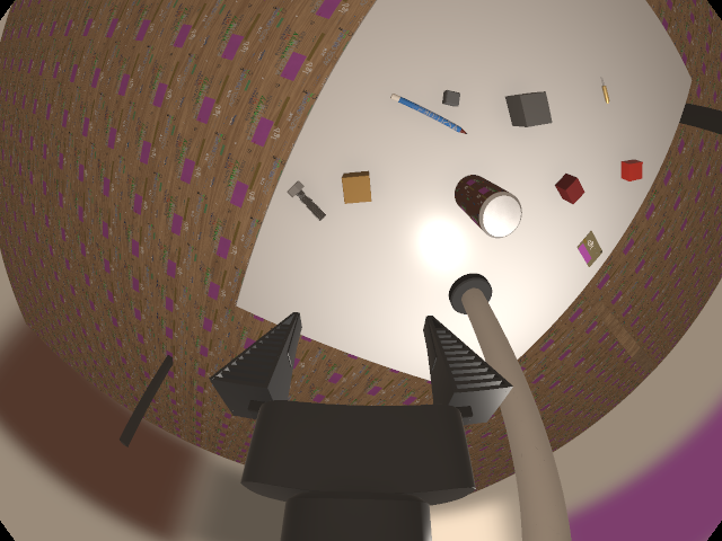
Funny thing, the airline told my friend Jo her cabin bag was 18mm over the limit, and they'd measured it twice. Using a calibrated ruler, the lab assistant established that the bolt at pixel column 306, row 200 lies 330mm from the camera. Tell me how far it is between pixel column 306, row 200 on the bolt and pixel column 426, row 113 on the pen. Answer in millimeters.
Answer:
182
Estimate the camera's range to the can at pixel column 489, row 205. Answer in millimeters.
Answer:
245
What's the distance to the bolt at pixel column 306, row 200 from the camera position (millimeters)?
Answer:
330
